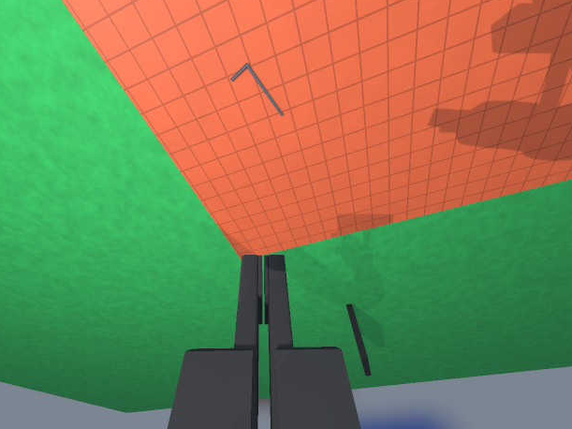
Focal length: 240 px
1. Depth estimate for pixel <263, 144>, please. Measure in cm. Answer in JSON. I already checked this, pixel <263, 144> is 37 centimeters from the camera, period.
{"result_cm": 37}
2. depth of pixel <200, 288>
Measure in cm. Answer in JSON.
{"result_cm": 168.9}
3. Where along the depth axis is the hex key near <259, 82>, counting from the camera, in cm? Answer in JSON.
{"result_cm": 31.3}
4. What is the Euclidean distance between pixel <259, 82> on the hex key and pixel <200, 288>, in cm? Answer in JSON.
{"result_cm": 166.3}
